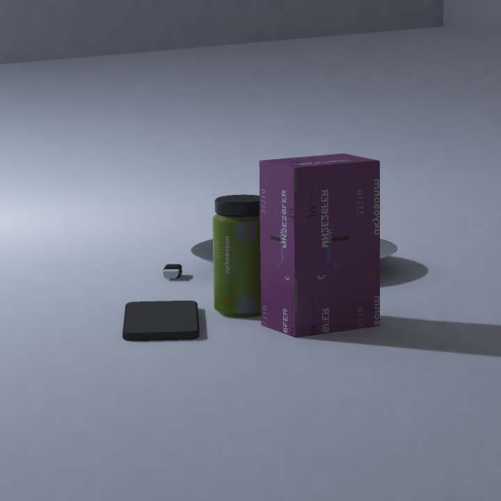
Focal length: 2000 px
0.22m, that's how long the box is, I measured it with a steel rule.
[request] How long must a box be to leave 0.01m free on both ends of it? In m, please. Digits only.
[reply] 0.24
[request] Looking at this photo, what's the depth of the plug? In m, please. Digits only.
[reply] 2.79
